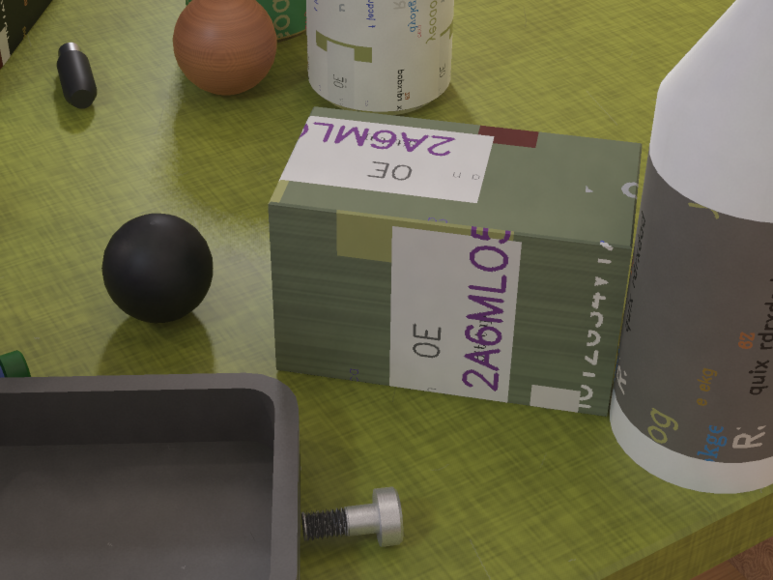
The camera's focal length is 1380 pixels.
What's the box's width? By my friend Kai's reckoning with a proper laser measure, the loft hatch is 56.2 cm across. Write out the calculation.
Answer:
Depth ≈ 47.5 cm
Endpoints: (270, 230), (626, 280)
Size in the image = √((626 − 270)² + (280 − 230)²) = 359 px
Actual size = depth × size in the image / focal length = 47.5 × 359 / 1380 = 12.4 cm
